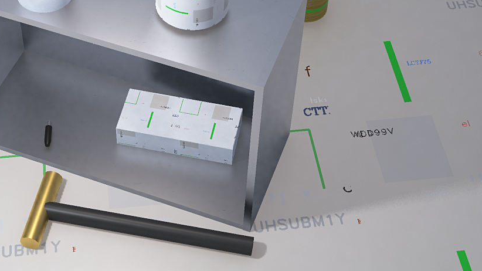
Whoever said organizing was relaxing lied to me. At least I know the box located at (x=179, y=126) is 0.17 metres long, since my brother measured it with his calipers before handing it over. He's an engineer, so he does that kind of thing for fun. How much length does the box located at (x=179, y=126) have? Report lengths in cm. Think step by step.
True span = 17.0 cm (as stated)
No estimate is needed, so the answer is 17.0 cm.
